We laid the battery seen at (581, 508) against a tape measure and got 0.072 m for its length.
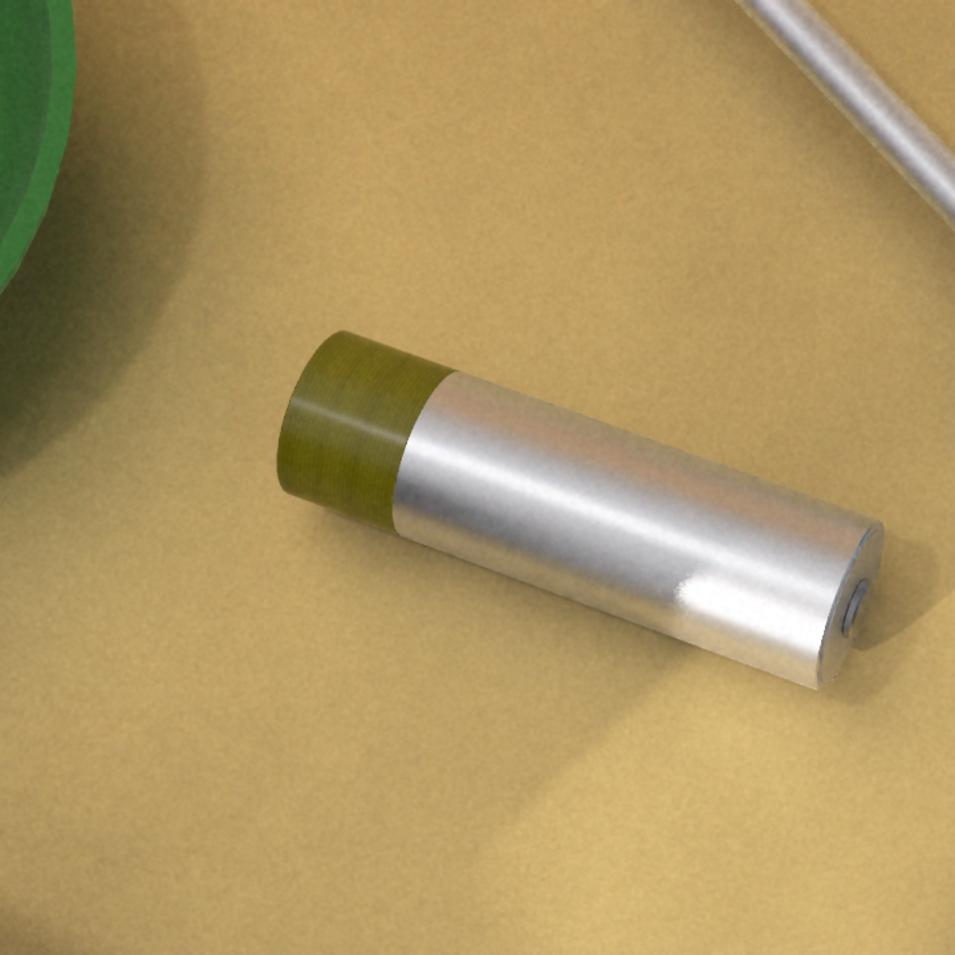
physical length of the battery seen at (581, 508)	0.072 m
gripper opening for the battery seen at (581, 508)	0.021 m
